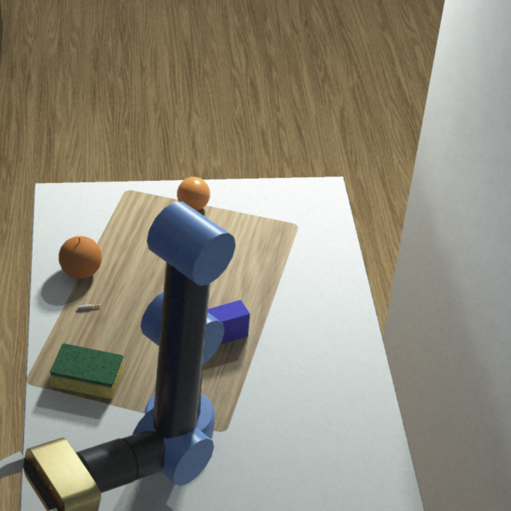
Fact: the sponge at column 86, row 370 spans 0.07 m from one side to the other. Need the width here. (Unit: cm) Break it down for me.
True size ≈ 7.0 cm (your figure)
No estimate is needed, so the answer is 7.0 cm.
